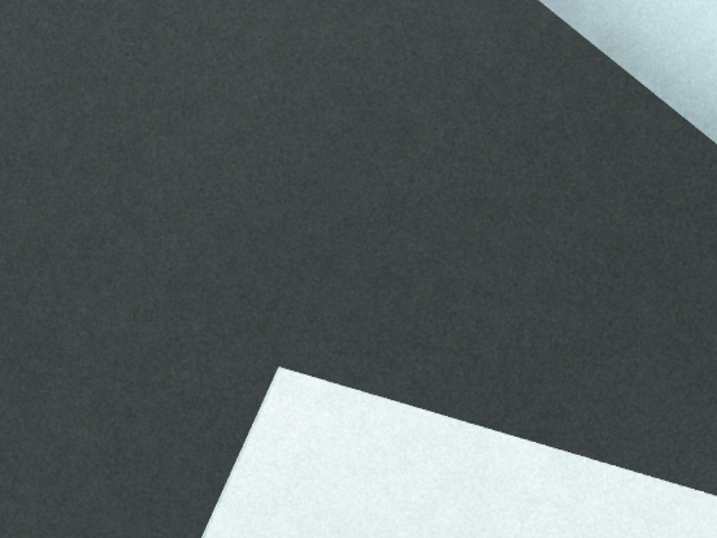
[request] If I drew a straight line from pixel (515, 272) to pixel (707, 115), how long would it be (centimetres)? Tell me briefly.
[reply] Measured point to point, pixel (515, 272) and pixel (707, 115) are 146.8 centimetres apart.
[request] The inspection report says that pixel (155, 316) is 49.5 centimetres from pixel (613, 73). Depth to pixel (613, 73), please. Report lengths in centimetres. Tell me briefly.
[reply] The distance between the lens and pixel (613, 73) is 243.9 centimetres.
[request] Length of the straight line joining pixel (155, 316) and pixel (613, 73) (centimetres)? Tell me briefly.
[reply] The direct distance between pixel (155, 316) and pixel (613, 73) works out to 49.5 centimetres.
